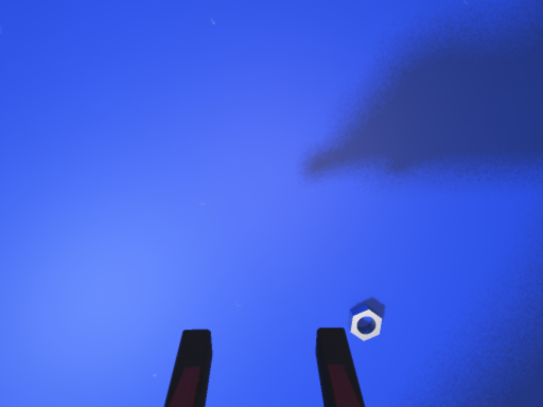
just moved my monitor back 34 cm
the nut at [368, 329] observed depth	22.4 cm
